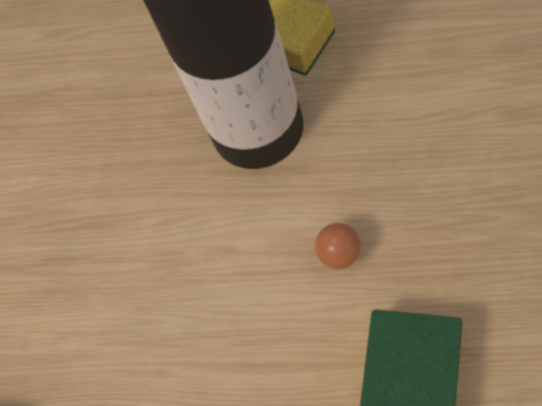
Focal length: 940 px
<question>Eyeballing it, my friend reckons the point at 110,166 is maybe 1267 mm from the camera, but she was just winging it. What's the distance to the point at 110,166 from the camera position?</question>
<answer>894 mm</answer>
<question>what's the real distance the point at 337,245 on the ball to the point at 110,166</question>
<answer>246 mm</answer>
